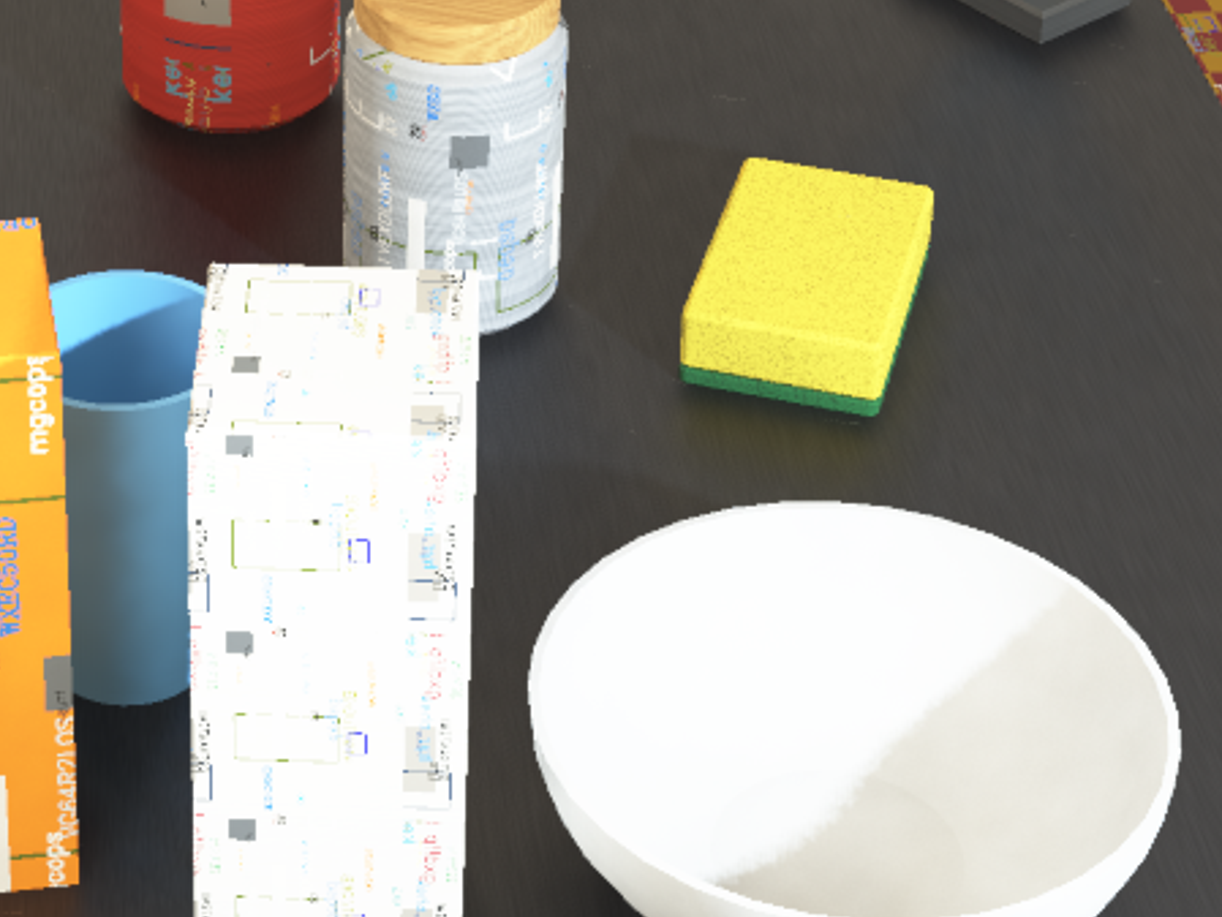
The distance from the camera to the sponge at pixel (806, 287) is 1.25 m.
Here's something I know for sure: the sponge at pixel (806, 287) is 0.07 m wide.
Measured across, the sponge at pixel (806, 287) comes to 0.07 m.
